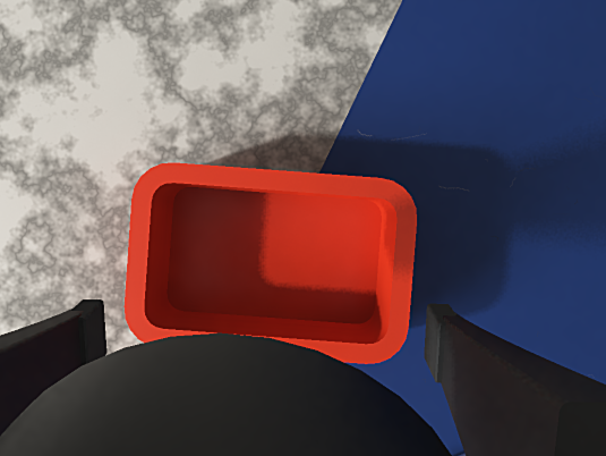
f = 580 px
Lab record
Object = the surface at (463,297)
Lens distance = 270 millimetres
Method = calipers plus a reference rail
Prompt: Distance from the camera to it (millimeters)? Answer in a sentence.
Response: The answer is 270 millimetres.

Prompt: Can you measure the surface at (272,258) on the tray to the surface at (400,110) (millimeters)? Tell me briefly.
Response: Straight line: 89 millimetres.

